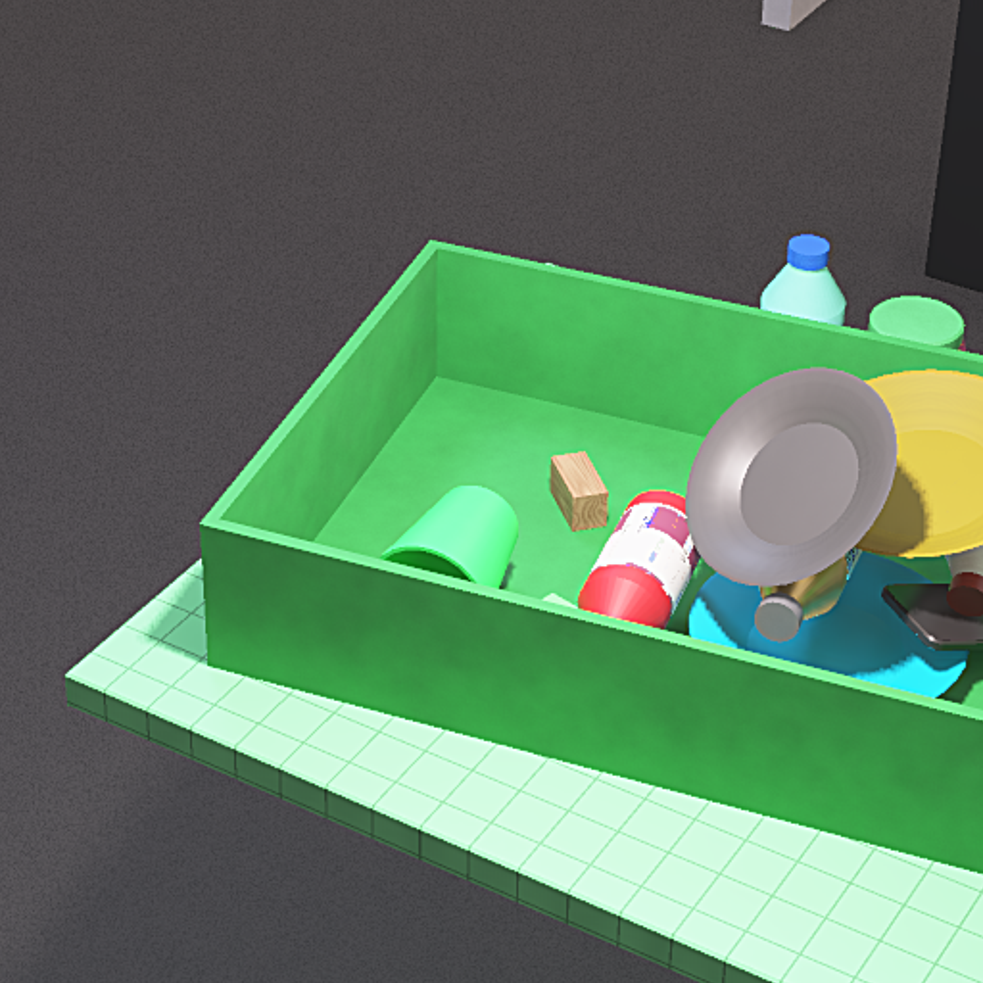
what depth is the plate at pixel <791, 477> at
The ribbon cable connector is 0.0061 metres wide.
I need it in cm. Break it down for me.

Real span ≈ 15.9 cm
Opposite edges: (706, 562), (876, 392)
Apparent span = √((876 − 706)² + (562 − 392)²) = 240 px
Focal length ≈ 2640 px
Distance = focal length × real span ÷ apparent span = 2640 × 15.9 ÷ 240 = 174.9 cm
